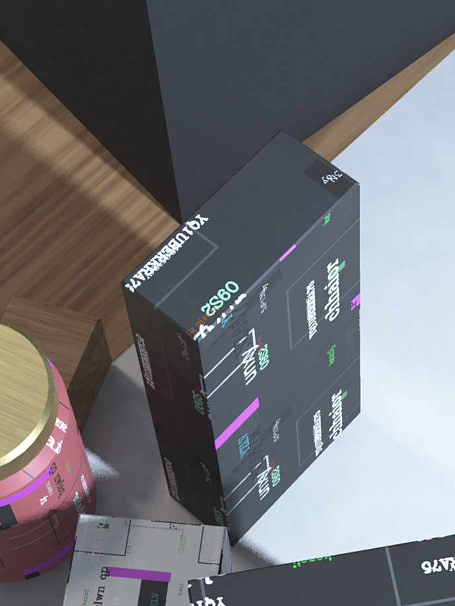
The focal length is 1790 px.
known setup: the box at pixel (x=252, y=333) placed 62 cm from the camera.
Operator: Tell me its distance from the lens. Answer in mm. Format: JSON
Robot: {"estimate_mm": 620}
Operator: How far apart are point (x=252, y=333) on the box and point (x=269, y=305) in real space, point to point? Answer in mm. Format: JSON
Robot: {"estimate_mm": 11}
